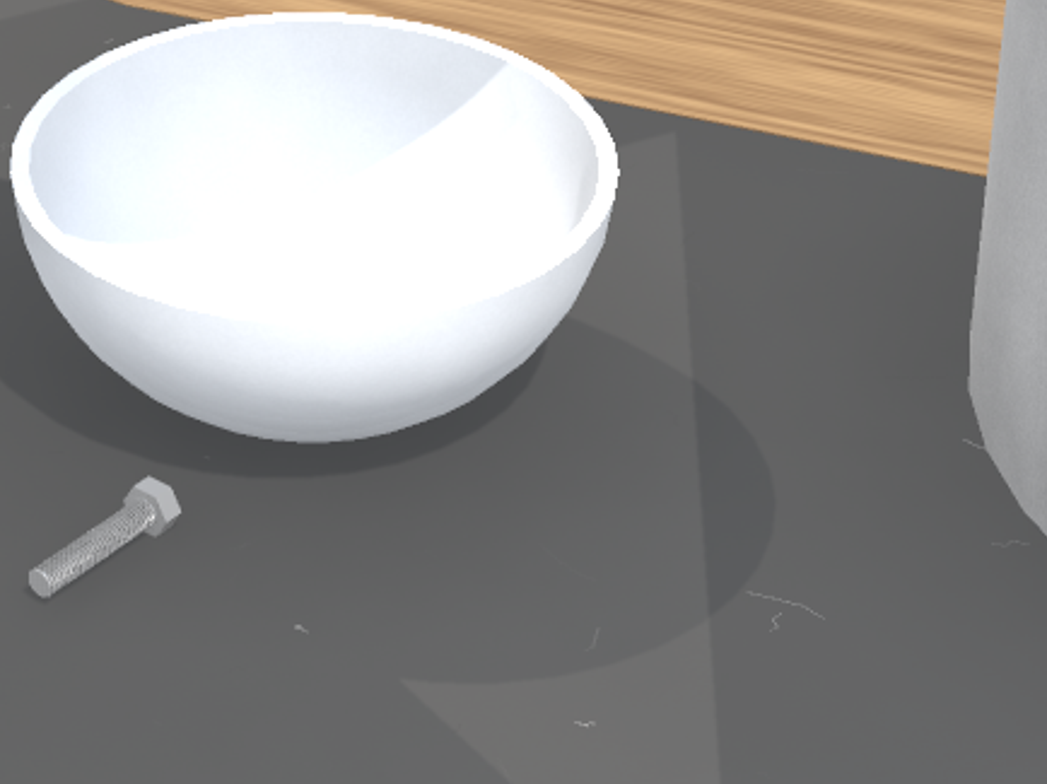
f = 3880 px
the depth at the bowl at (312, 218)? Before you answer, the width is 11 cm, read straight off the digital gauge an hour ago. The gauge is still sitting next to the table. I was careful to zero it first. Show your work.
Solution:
Actual size ≈ 11.0 cm (from the question)
Opposite edges: (22, 226), (606, 226)
Size in pixels = 606 - 22 = 584 px
Depth = focal length * actual size / size in pixels = 3880 * 11.0 / 584 = 73.1 cm
